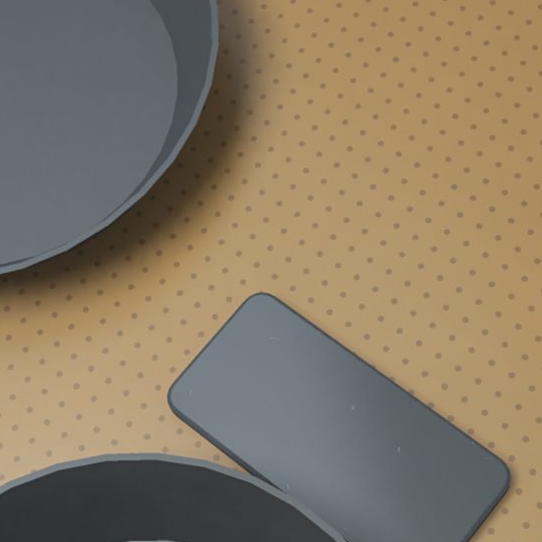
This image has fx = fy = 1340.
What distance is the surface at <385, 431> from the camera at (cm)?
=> 57.5
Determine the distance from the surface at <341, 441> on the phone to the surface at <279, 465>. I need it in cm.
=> 2.9
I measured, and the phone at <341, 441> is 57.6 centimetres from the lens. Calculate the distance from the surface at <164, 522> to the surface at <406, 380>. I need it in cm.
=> 12.4
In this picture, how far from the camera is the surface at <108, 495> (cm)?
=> 55.7
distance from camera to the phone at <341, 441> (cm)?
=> 57.6
